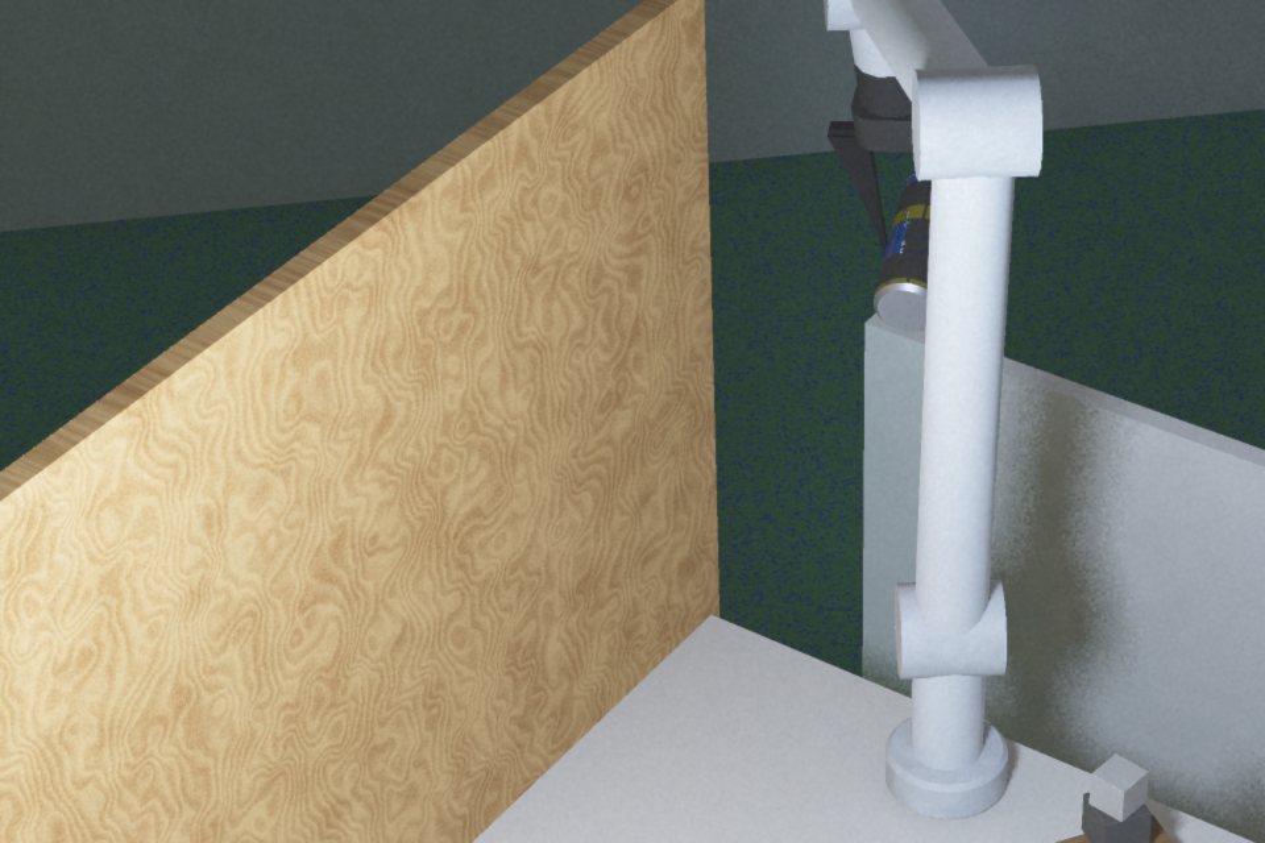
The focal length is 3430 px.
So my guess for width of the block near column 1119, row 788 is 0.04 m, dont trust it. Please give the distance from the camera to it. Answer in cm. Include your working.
Physical span ≈ 4.4 cm
Endpoints: (1093, 773), (1144, 801)
Apparent span = √((1144 - 1093)² + (801 - 773)²) = 58 px
Depth = focal length × physical span / apparent span = 3430 × 4.4 / 58 = 260.2 cm
